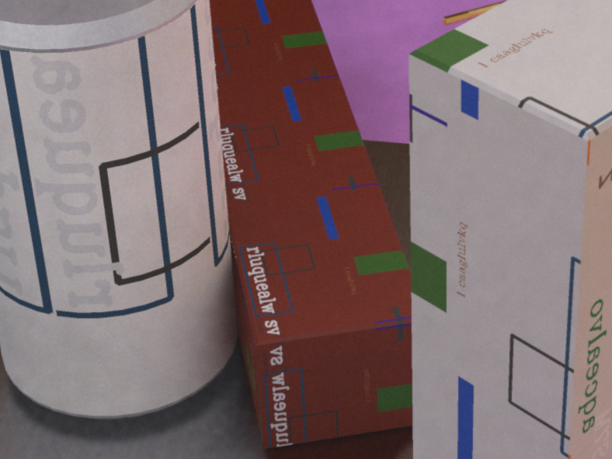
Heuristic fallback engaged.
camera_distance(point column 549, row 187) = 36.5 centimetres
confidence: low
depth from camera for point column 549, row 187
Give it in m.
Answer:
0.27
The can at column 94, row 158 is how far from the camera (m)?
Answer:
0.417
